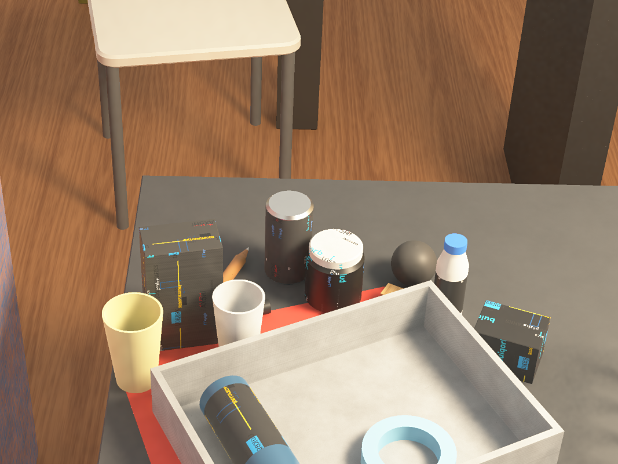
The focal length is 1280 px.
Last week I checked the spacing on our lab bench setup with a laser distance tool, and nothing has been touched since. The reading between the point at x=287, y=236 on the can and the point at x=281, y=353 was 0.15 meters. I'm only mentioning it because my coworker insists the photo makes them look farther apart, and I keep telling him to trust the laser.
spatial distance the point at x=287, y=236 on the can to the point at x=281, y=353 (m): 0.15
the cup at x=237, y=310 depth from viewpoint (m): 1.34
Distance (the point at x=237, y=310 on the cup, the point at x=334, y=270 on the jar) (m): 0.12
